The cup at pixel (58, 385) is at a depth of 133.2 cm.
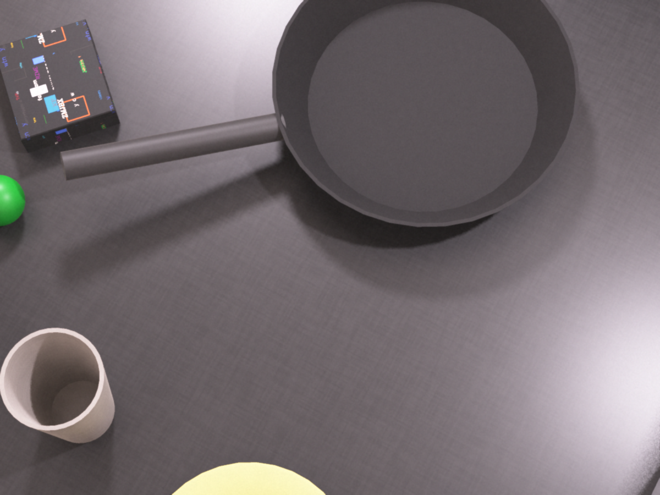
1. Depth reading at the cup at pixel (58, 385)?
133.2 cm
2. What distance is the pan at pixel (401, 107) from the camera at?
143.6 cm
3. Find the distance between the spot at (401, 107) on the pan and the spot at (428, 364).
28.1 cm
